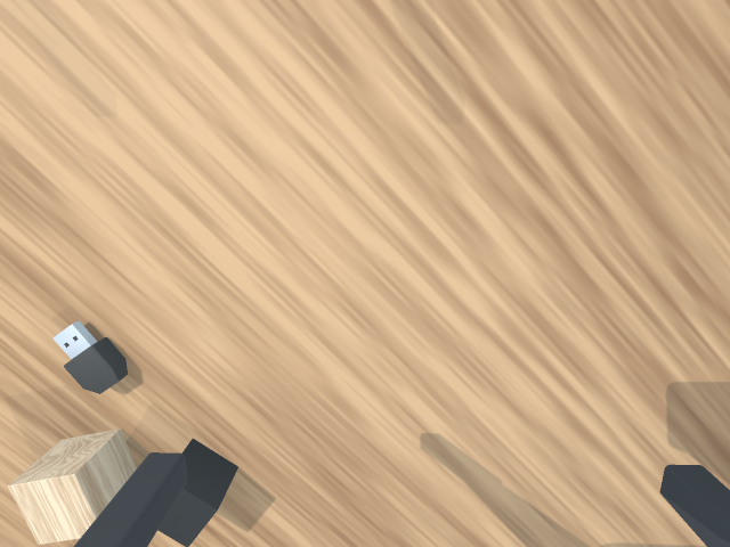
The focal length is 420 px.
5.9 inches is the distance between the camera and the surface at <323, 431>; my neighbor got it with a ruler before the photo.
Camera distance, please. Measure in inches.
I'll go with the given 5.9 inches.
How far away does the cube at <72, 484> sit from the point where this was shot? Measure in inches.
It's 5.2 inches away.
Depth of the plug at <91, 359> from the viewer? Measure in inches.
That's 5.4 inches.
